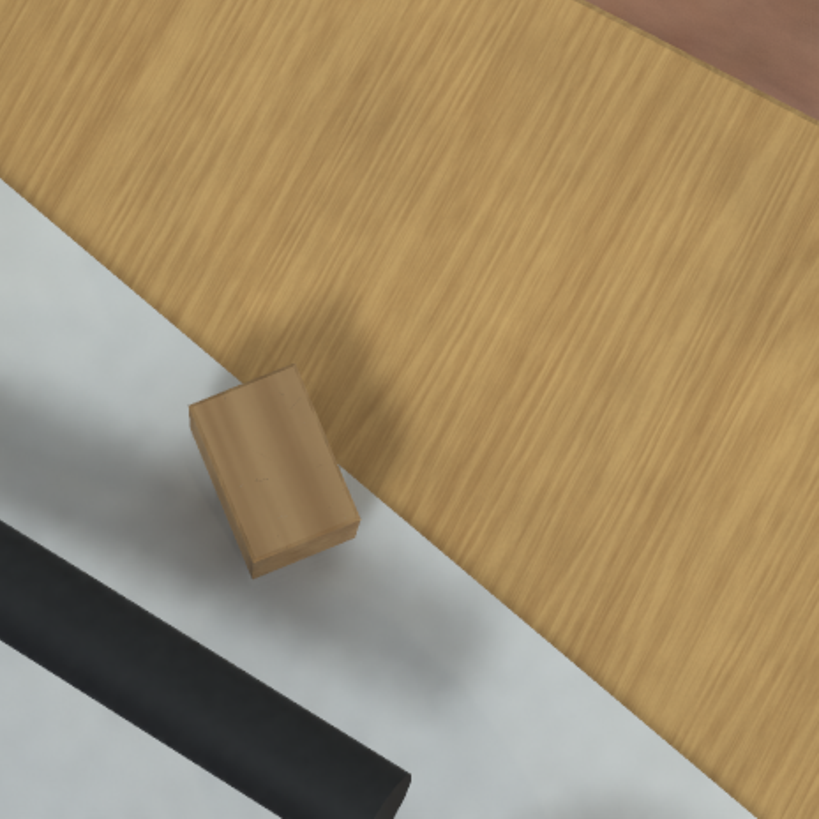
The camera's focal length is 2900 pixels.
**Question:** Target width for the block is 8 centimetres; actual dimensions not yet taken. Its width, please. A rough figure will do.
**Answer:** 3 centimetres.

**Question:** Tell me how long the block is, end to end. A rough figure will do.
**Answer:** 4 centimetres.

